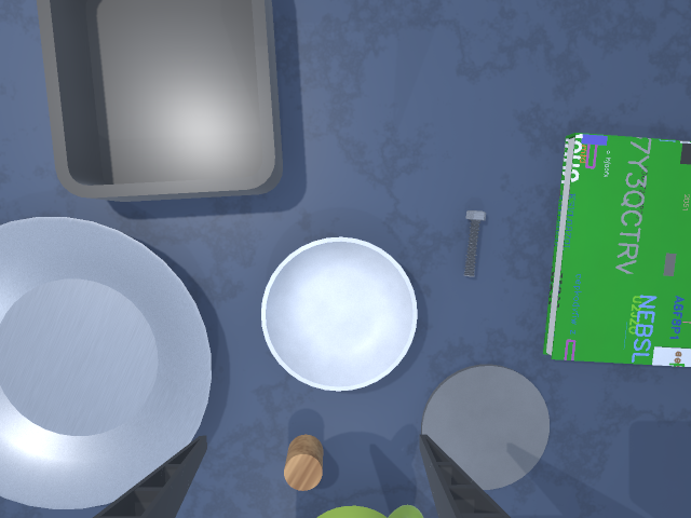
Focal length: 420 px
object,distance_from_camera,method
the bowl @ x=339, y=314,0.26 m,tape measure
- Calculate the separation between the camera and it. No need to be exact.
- 0.26 m
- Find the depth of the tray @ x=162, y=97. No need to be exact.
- 0.25 m
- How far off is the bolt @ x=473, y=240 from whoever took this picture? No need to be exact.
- 0.25 m
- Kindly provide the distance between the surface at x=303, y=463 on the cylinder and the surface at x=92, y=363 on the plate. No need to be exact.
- 0.14 m
